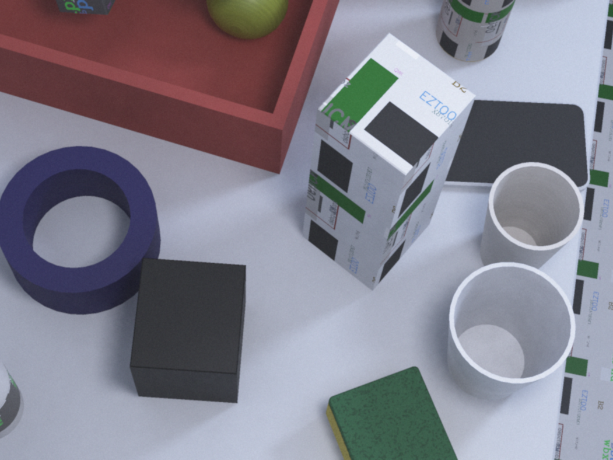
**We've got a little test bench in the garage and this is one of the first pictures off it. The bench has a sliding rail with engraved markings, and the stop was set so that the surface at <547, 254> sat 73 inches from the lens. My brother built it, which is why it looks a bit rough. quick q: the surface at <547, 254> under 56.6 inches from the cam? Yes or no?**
no

